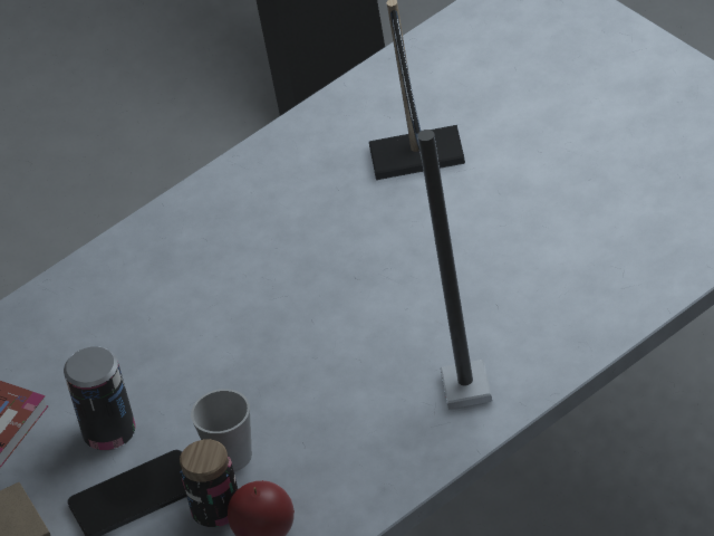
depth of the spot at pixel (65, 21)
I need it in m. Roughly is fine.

Around 5.4 m

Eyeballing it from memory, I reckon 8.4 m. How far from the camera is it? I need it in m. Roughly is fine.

Around 5.4 m

